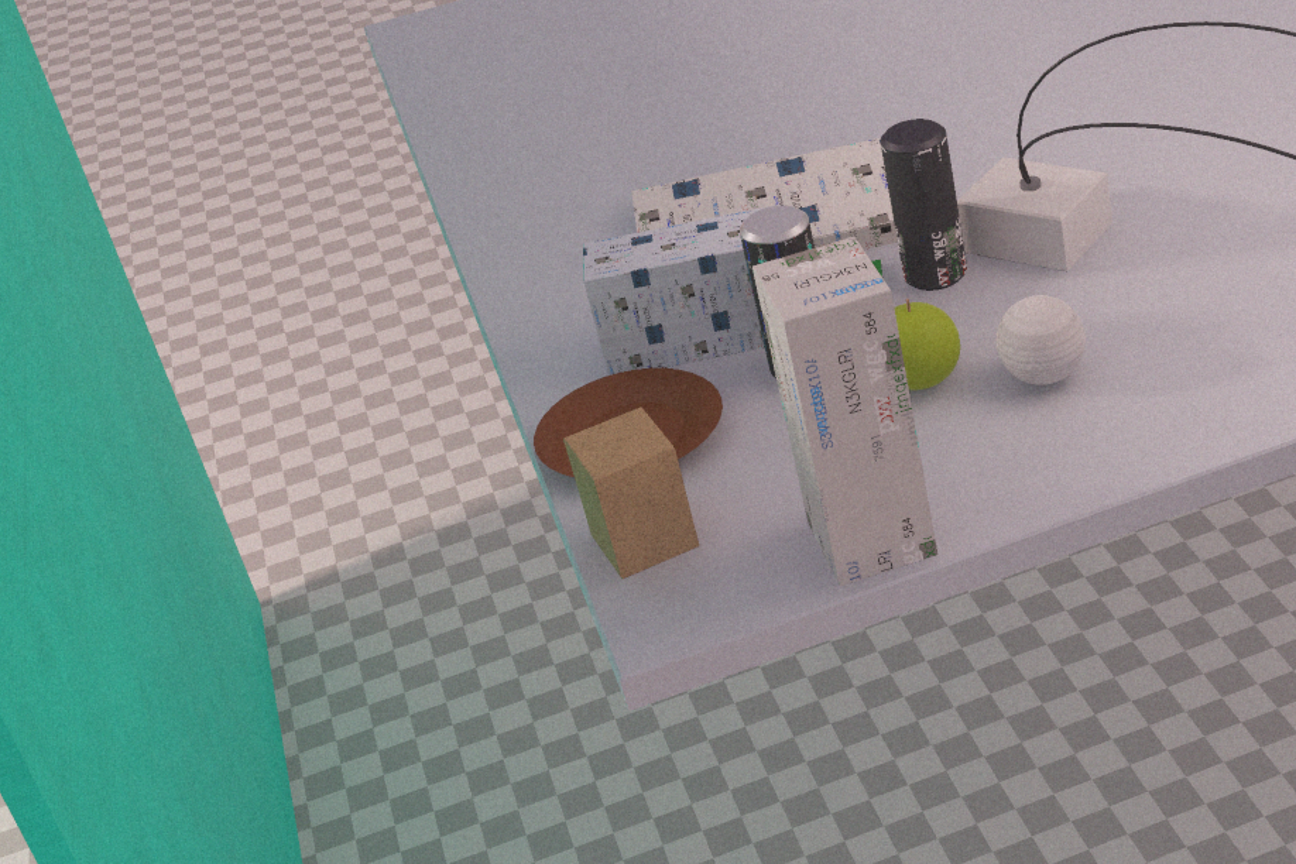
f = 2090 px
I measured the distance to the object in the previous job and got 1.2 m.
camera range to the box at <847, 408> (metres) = 1.33
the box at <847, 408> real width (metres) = 0.08
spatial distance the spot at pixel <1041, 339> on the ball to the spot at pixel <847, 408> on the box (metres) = 0.24
